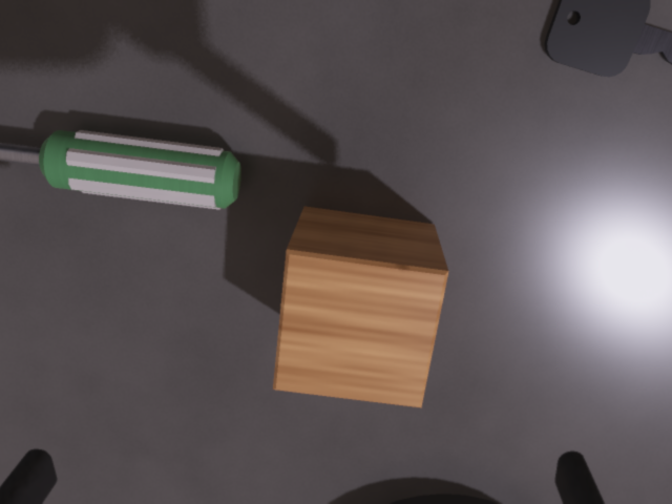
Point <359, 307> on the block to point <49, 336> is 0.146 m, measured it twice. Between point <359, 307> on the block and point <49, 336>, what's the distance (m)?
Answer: Straight line: 0.146 m.
